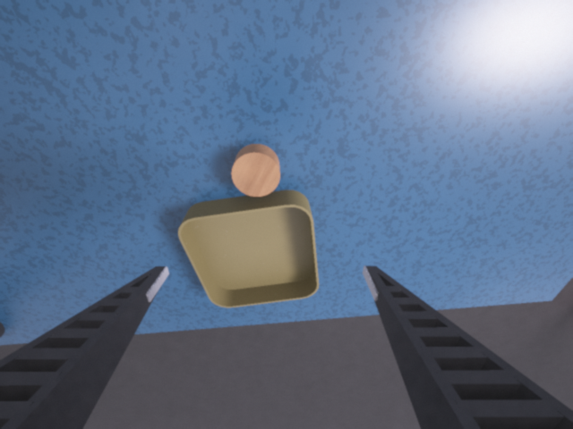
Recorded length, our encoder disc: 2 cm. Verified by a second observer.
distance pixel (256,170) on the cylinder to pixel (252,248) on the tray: 10 cm.
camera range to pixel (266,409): 225 cm.
